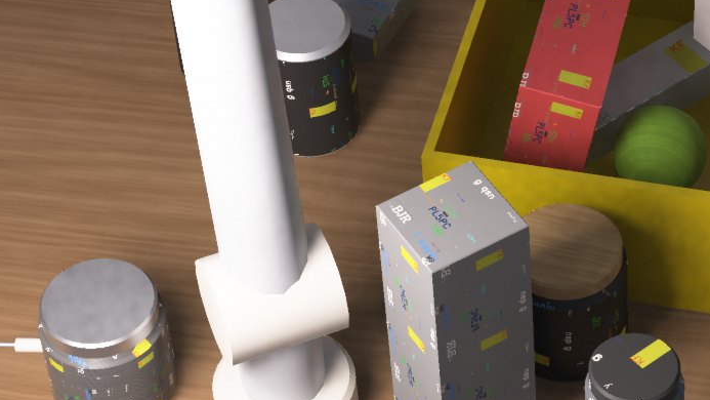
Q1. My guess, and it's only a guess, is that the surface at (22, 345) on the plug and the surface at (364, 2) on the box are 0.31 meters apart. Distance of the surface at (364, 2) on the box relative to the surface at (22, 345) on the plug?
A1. ~0.41 meters

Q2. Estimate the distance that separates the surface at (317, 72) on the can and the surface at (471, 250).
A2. ~0.35 meters

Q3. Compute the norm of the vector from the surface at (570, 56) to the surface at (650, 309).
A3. ~0.19 meters

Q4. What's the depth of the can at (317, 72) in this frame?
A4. ~2.08 meters

